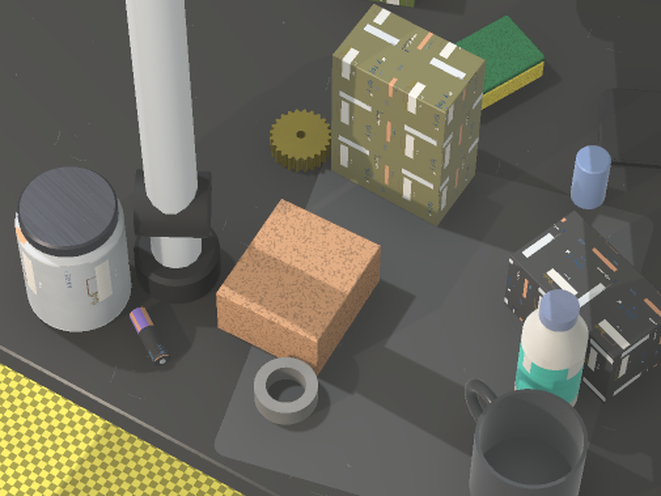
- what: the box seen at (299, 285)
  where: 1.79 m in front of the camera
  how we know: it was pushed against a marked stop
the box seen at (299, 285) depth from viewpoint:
1.79 m
